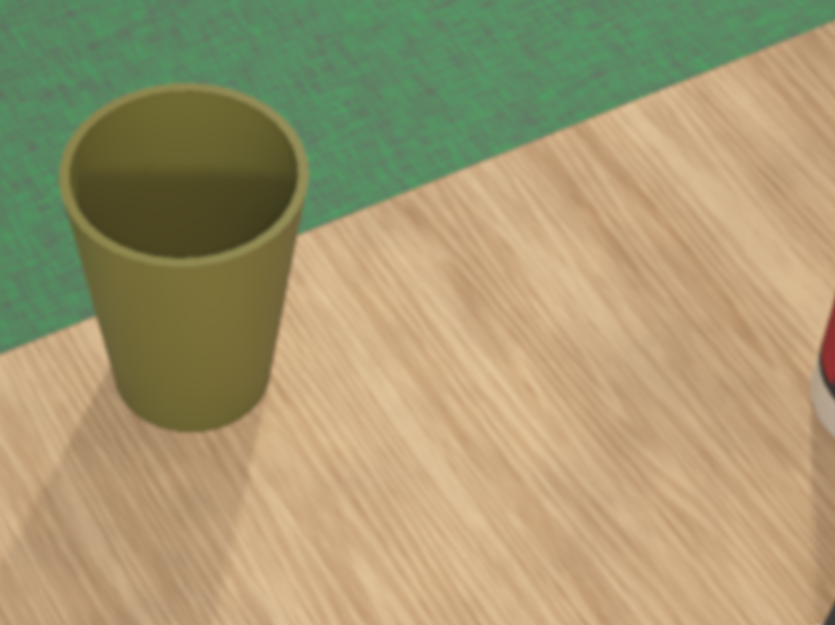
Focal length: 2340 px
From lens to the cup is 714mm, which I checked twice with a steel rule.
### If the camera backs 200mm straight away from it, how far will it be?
914mm

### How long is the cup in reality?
104mm

